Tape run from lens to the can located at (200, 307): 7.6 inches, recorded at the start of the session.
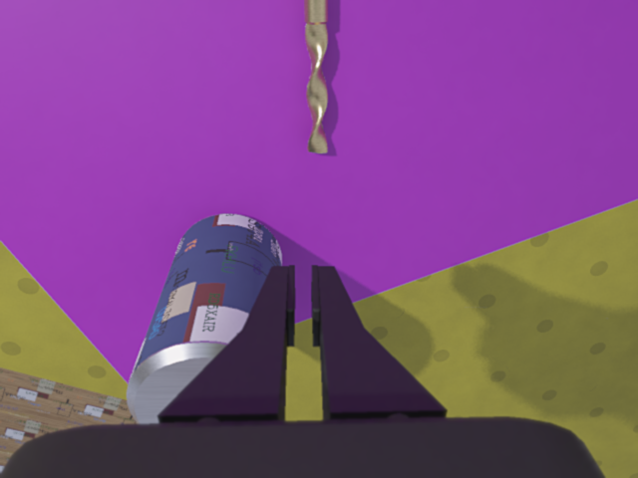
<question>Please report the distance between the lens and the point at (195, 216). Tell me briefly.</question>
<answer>The depth is 10.9 inches.</answer>
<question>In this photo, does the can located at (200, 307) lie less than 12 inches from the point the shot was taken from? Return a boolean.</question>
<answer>true</answer>
